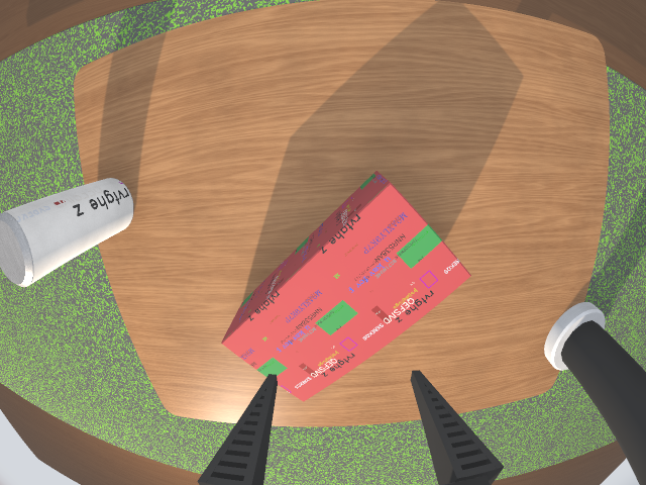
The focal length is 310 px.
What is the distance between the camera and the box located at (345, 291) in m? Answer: That's 0.201 metres.
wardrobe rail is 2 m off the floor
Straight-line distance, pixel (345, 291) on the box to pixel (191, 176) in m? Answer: About 0.161 metres, straight-line.
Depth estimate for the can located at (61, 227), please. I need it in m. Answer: I'd say 0.16 metres.
